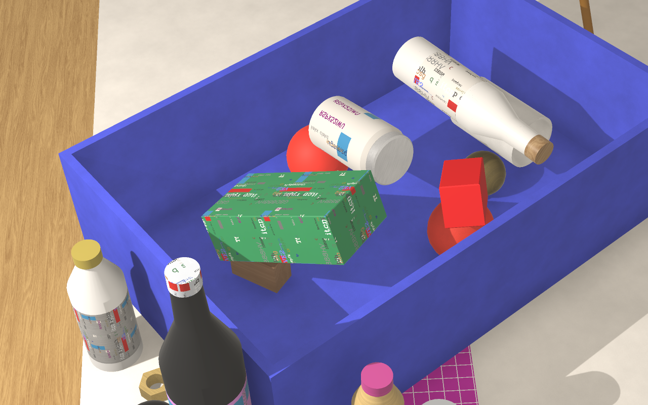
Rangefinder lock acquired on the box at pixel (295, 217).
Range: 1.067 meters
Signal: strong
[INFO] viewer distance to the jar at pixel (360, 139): 1.155 meters
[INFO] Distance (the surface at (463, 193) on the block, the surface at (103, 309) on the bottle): 0.375 meters
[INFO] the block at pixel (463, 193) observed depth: 1.097 meters
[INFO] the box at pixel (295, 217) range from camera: 1.067 meters
